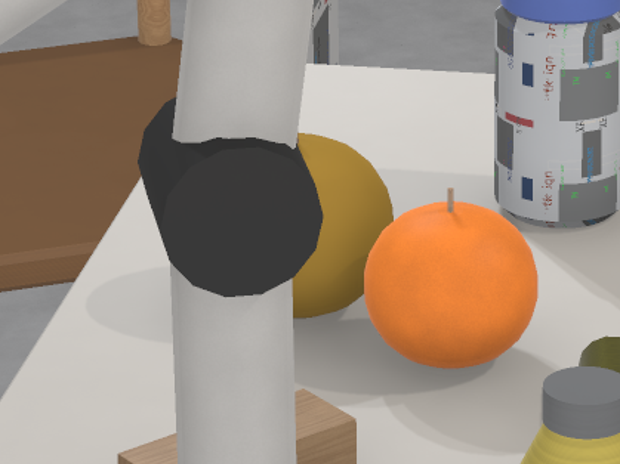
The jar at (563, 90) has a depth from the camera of 1570 millimeters.
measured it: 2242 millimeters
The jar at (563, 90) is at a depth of 2242 millimeters.
